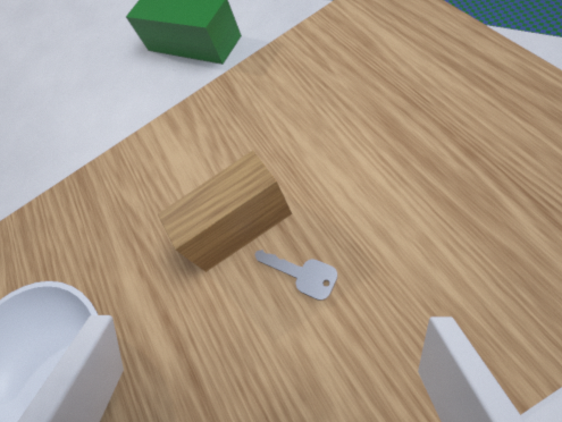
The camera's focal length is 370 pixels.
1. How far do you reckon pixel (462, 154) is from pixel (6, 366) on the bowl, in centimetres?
30.2 cm
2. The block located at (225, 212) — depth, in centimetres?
19.3 cm
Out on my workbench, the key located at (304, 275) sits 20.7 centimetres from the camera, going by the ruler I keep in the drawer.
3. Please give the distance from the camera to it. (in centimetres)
20.7 cm
